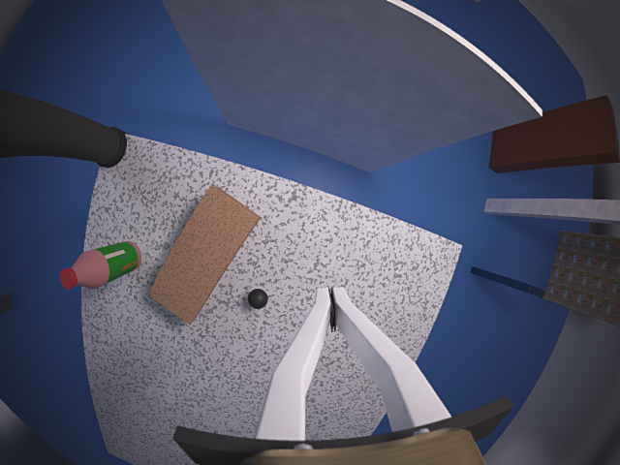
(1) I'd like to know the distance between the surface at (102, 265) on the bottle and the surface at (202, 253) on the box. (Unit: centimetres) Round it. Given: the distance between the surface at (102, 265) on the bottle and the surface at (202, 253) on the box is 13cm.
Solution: It's 13cm.
